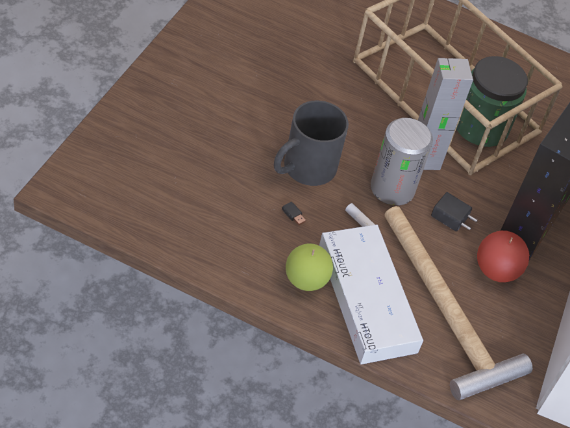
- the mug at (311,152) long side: 12 cm
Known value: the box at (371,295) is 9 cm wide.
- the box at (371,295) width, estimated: 9 cm
